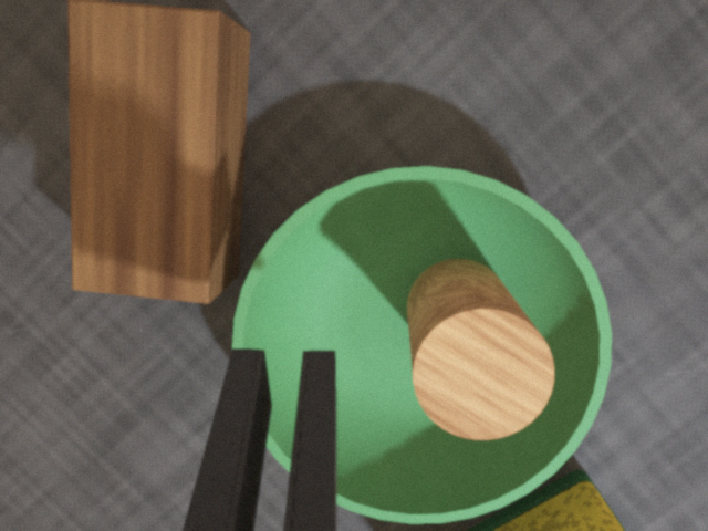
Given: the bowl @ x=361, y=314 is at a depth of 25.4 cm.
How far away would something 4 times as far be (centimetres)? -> 101.6
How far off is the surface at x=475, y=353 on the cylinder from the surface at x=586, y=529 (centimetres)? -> 10.9
